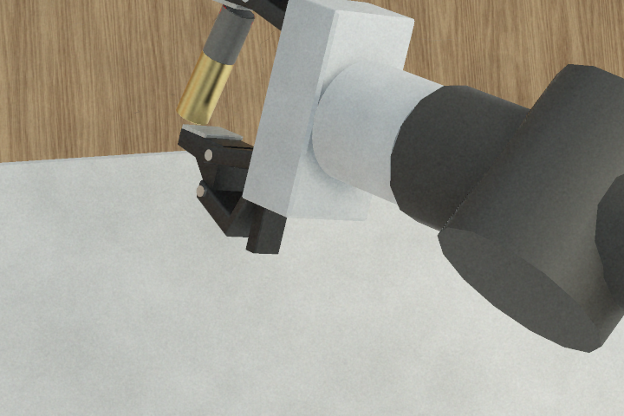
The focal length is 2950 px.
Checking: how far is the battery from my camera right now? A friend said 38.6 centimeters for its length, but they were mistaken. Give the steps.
Actual size ≈ 5.1 cm
Endpoints: (189, 121), (239, 9)
Apparent size = √((239 − 189)² + (121 − 9)²) = 123 px
Distance from the camera = focal length × actual size / apparent size = 2950 × 5.1 / 123 = 122.3 cm
